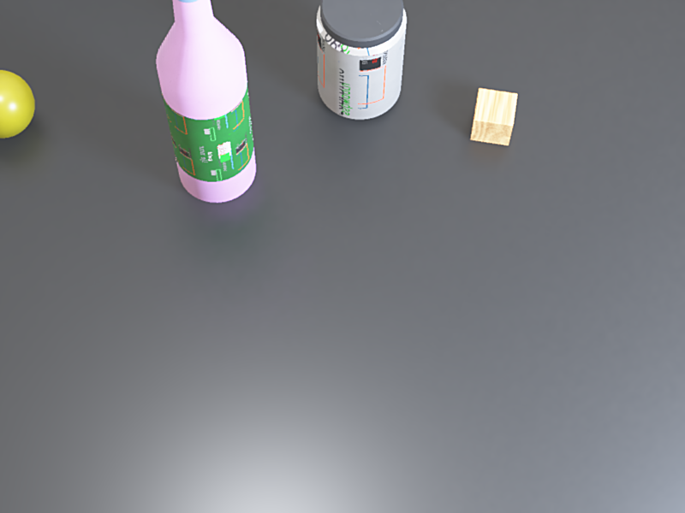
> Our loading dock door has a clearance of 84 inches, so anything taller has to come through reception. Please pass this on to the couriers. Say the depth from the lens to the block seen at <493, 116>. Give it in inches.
That's 50 inches.
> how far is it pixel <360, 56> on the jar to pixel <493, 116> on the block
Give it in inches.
Roughly 6 inches in a straight line.
